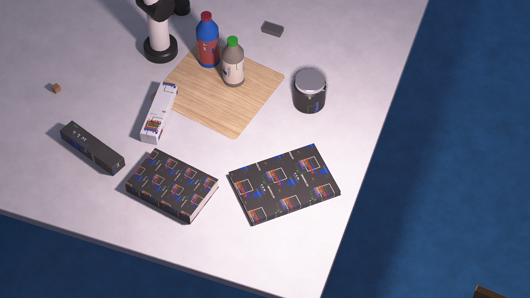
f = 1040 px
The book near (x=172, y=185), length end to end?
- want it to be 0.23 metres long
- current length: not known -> 0.2 metres
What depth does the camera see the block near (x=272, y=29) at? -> 3.03 metres
